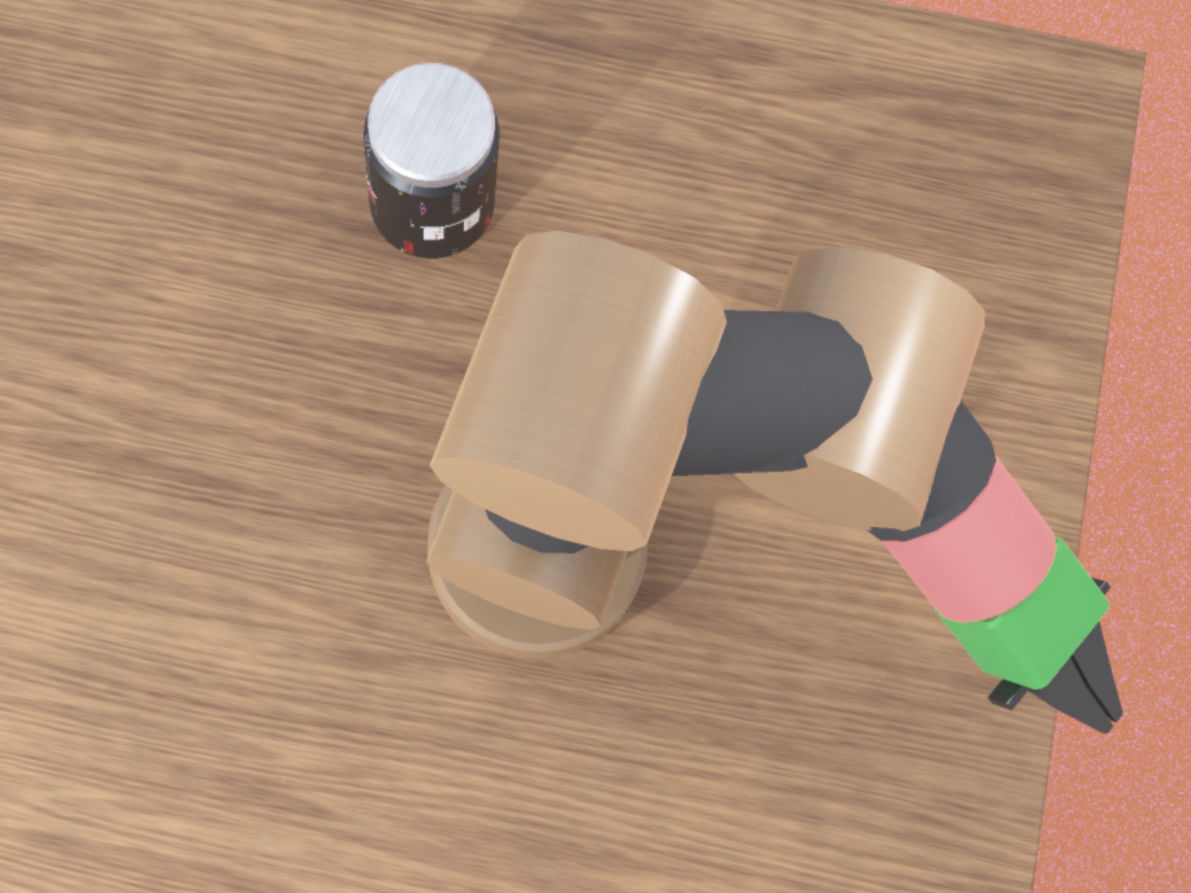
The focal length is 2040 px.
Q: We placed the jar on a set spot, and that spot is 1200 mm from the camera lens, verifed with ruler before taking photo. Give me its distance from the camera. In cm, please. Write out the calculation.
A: Distance = 120.0 cm, as given
Answer: 120.0 cm
